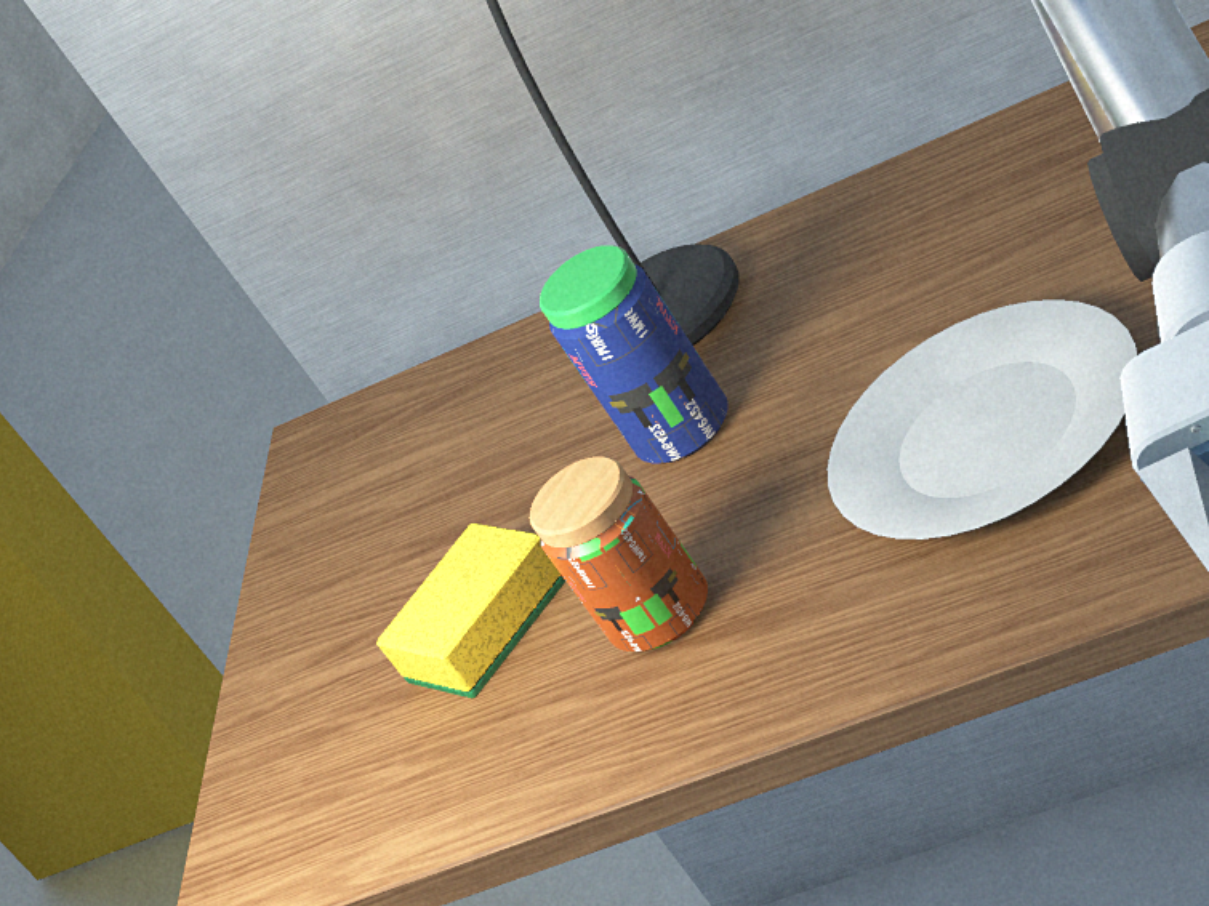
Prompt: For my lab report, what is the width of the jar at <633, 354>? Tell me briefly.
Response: Approximately 0.2 ft.

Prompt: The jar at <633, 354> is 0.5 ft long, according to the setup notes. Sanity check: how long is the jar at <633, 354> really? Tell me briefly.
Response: It's 0.5 ft long.

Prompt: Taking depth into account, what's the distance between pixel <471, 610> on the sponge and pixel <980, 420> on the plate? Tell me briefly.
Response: Straight line: 1.1 ft.

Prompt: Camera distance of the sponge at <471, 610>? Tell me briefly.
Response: It's 6.2 ft away.

